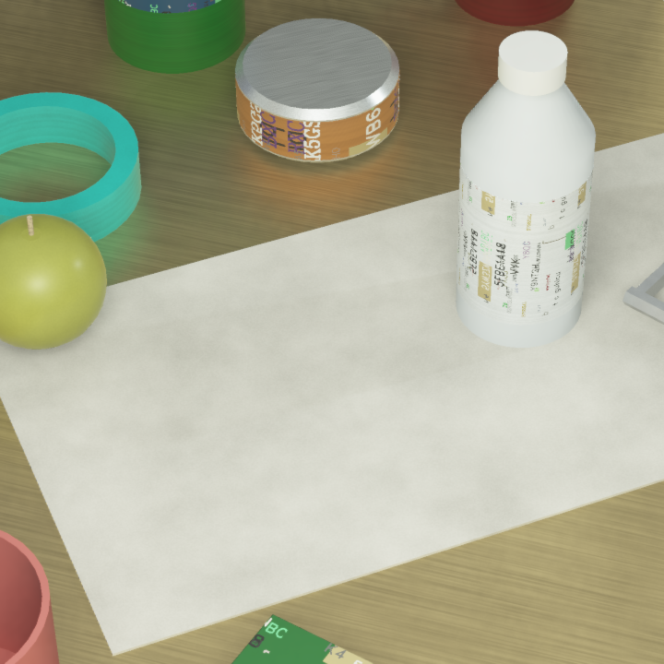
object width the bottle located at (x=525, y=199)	2 inches
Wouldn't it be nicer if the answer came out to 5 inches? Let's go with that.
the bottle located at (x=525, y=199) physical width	2 inches
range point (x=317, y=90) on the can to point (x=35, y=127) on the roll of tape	6 inches
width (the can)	3 inches
